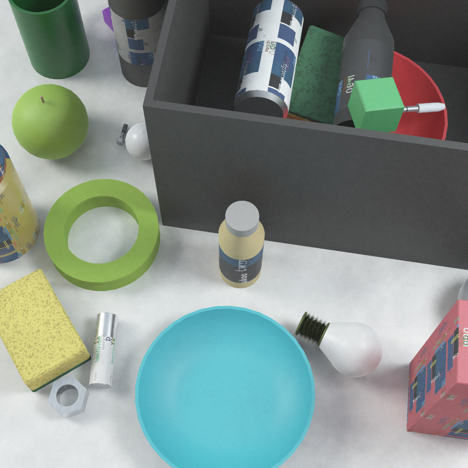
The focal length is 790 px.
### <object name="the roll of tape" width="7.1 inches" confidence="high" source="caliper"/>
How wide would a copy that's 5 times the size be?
That would be 35.5 inches.

